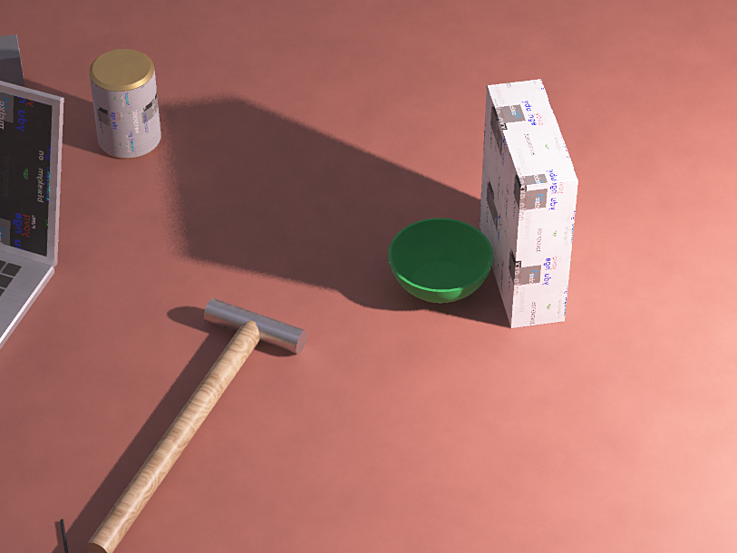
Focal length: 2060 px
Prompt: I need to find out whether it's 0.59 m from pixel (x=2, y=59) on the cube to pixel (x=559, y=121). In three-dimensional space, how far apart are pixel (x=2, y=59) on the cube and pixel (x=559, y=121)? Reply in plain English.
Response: Approximately 0.67 m.

